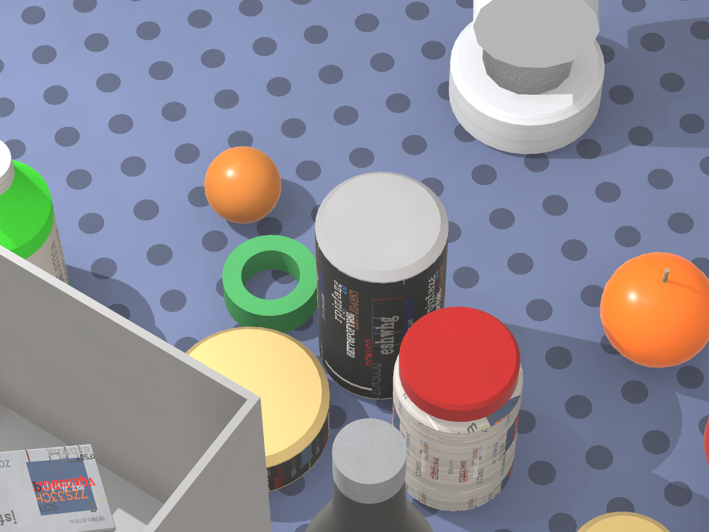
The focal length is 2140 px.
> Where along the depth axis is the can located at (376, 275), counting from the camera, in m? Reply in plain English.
The range from the camera to the can located at (376, 275) is 1.037 m.
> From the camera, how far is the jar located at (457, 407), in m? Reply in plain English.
The camera is separated from the jar located at (457, 407) by 1.012 m.
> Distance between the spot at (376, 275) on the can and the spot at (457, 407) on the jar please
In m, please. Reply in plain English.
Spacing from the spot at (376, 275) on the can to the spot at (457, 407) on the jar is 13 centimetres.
Straight-line distance, the spot at (376, 275) on the can to the spot at (457, 407) on the jar: 0.13 m.
